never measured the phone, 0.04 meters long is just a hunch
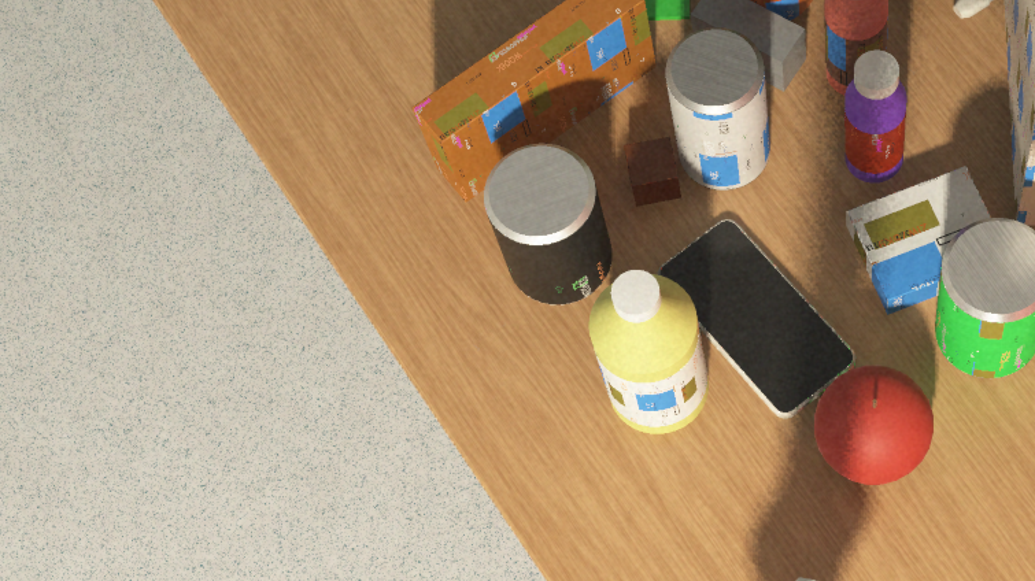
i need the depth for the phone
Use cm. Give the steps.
Physical size ~ 14.5 cm
Endpoints: (690, 243), (823, 393)
Size in the image = sqrt((823 - 690)**2 + (393 - 243)**2) = 200 px
Focal length ~ 2040 px
Distance from the camera = focal length * physical size / size in the image = 2040 * 14.5 / 200 = 147.9 cm
